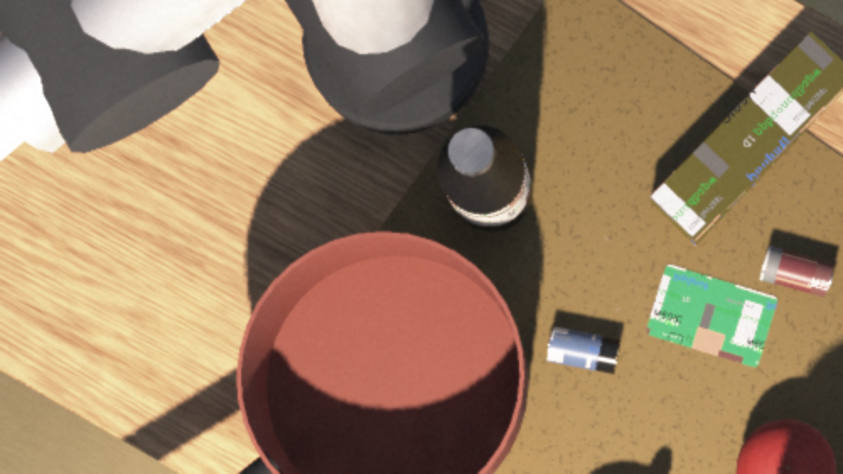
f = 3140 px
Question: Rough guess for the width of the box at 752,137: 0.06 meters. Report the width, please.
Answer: 0.05 meters

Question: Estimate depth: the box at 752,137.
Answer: 2.29 meters

